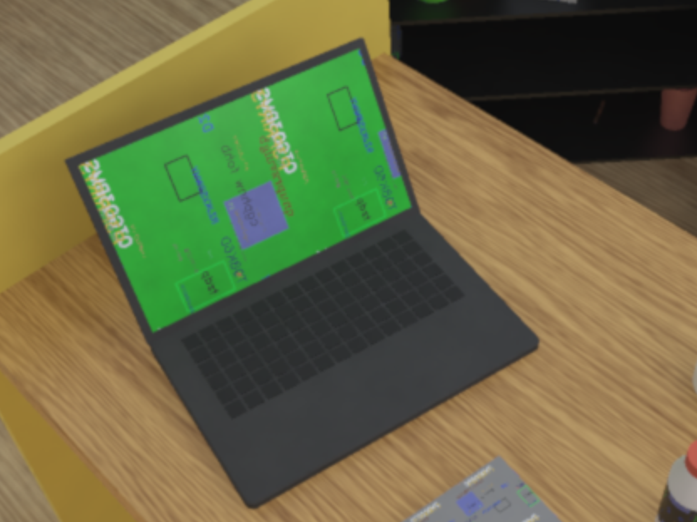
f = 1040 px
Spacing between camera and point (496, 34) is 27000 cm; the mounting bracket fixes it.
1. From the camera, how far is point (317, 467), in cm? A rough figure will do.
93 cm
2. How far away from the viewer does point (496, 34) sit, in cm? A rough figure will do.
Roughly 212 cm. The 27000 cm figure must have the wrong number or unit.
